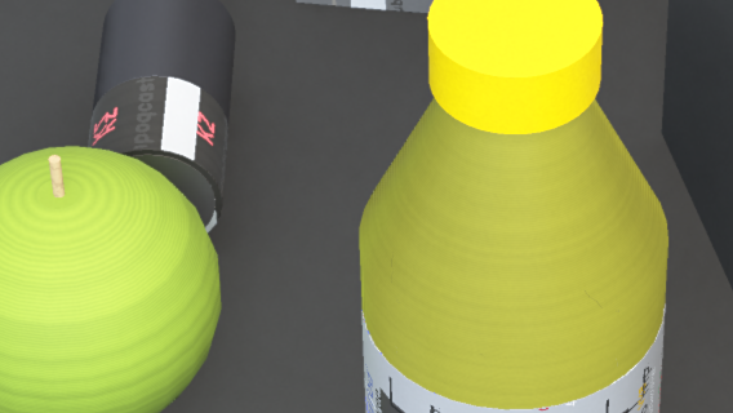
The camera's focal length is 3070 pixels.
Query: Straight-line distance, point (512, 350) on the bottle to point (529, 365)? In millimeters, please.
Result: 5 millimetres
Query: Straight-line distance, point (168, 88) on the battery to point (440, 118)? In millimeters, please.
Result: 195 millimetres
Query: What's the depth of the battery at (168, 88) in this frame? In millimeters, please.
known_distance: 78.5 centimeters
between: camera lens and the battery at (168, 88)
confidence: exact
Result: 785 millimetres
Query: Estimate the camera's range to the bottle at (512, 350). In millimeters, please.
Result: 591 millimetres
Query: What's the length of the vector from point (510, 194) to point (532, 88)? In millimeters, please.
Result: 25 millimetres
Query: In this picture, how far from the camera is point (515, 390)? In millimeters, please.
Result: 599 millimetres
